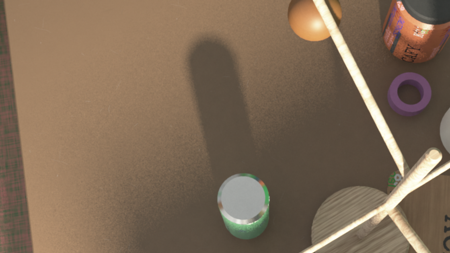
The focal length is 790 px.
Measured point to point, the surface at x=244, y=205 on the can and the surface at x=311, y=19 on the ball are 275 mm apart.
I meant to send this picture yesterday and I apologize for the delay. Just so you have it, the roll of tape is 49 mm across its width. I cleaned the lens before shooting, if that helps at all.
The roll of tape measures 49 mm across.
